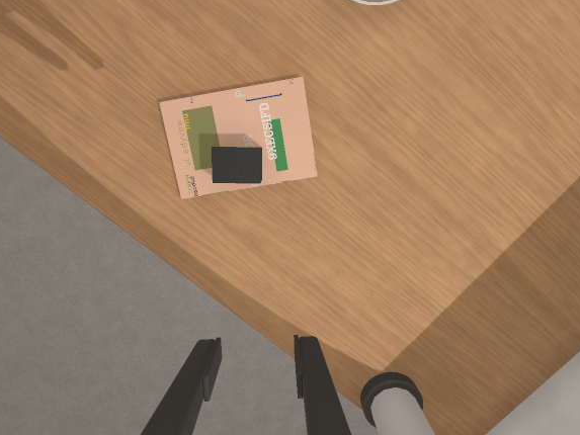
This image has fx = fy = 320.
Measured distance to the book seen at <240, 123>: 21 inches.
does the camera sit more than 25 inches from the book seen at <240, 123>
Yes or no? no
